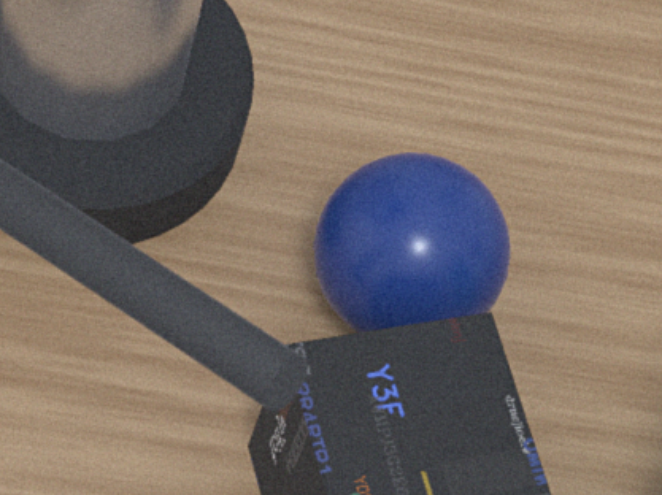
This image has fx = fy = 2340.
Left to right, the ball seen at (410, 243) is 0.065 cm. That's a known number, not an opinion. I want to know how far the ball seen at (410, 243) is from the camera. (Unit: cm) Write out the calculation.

0.065 cm can't be right, so I'll go by the picture.
Actual span: about 6.5 cm
Opposite edges: (314, 253), (506, 223)
Apparent span = sqrt((506 - 314)^2 + (253 - 223)^2) = 194 px
Depth = focal length * actual span / apparent span = 2340 * 6.5 / 194 = 78.4 cm
